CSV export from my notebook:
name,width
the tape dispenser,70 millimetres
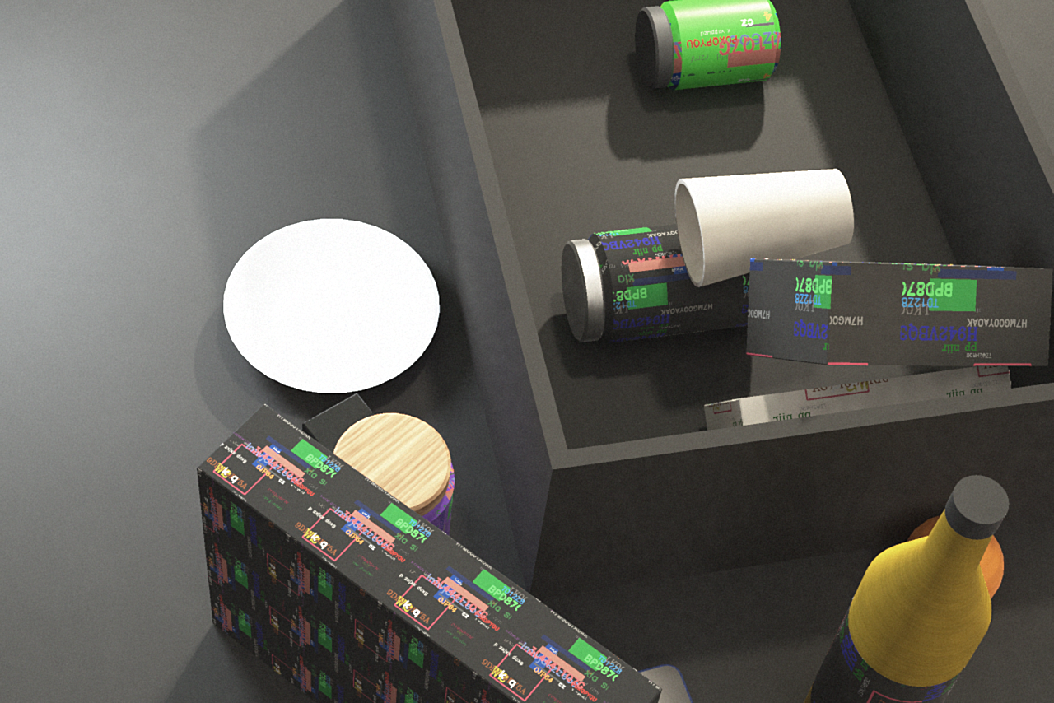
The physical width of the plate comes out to 154 millimetres.
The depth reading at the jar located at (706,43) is 1545 millimetres.
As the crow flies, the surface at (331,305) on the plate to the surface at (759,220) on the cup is 325 millimetres.
